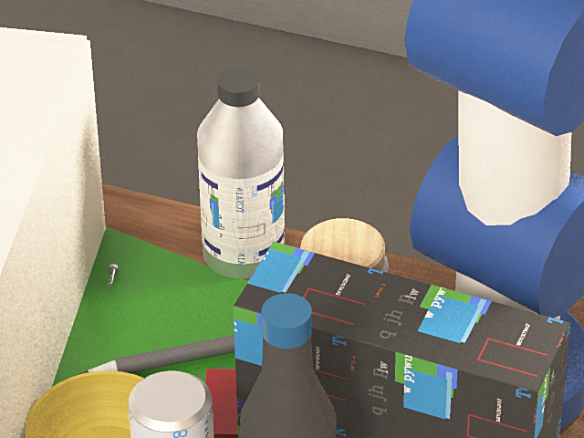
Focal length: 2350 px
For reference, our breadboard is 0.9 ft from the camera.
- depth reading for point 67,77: 5.4 ft.
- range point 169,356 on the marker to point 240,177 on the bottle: 0.5 ft.
